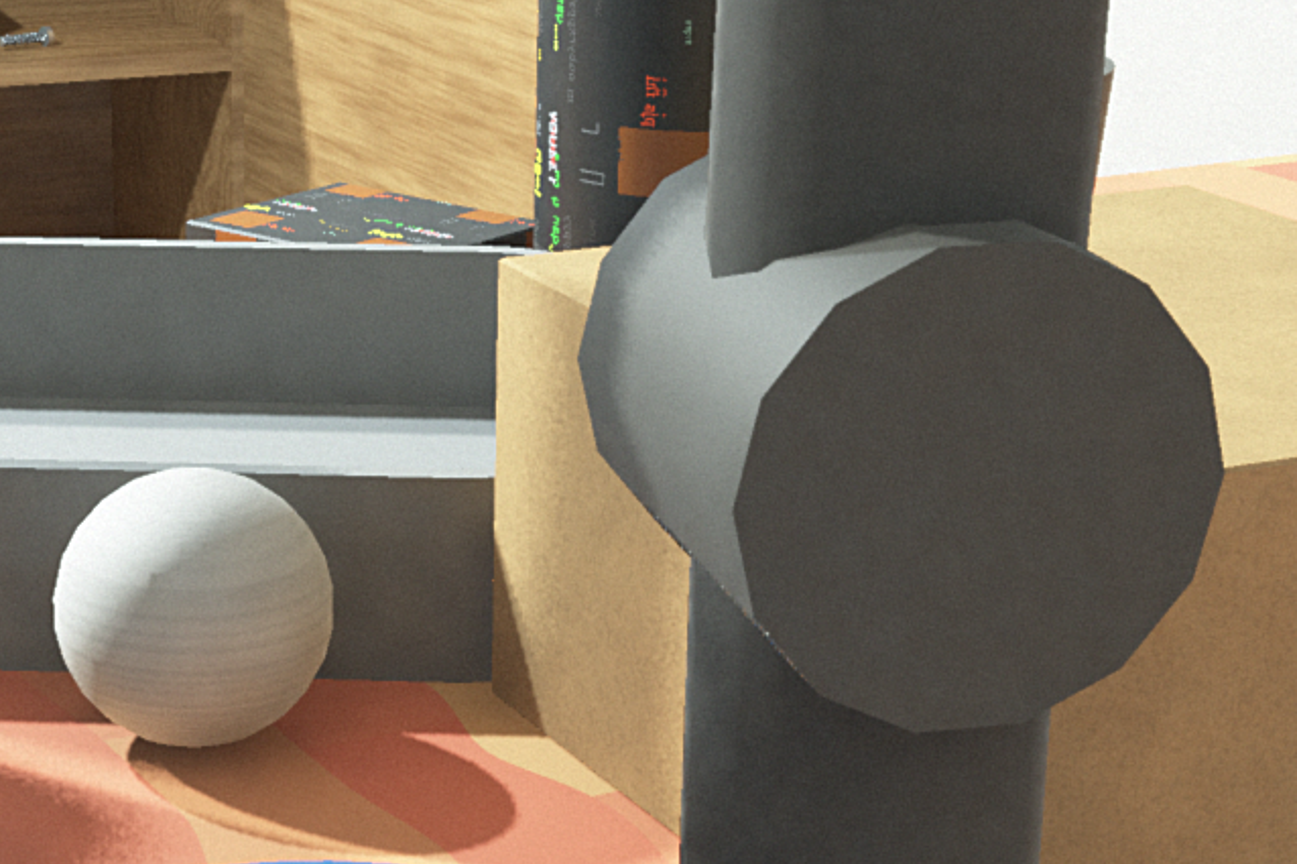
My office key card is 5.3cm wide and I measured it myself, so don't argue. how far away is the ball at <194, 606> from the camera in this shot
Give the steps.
True span ≈ 5.5 cm
Endpoints: (55, 606), (332, 606)
Span in the image = 332 − 55 = 277 px
Focal length ≈ 3300 px
Depth = focal length × true span / span in the image = 3300 × 5.5 / 277 = 65.5 cm
